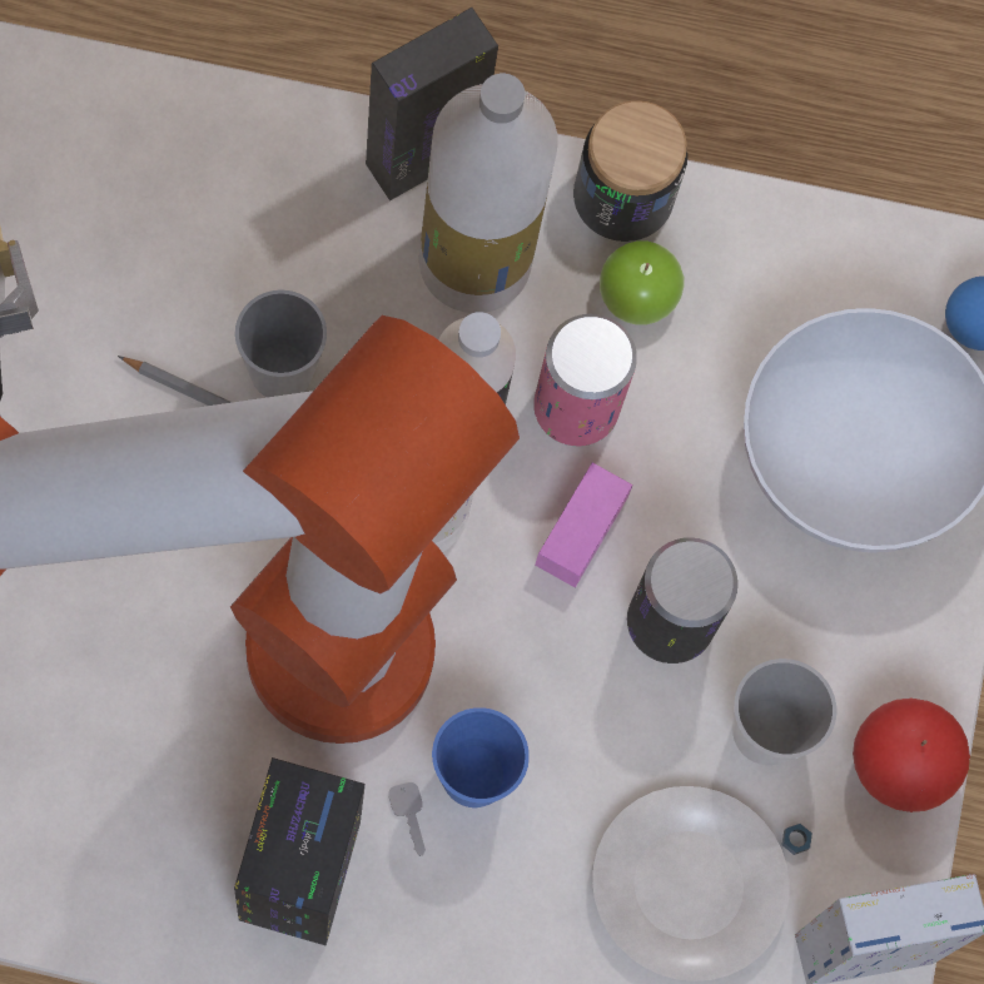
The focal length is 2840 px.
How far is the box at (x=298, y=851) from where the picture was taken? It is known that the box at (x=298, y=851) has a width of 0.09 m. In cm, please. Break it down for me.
Actual size: about 9.0 cm (from the question)
Endpoints: (249, 837), (348, 865)
Size in pixels = sqrt((348 - 249)^2 + (865 - 837)^2) = 103 px
Depth = focal length * actual size / size in pixels = 2840 * 9.0 / 103 = 248.2 cm
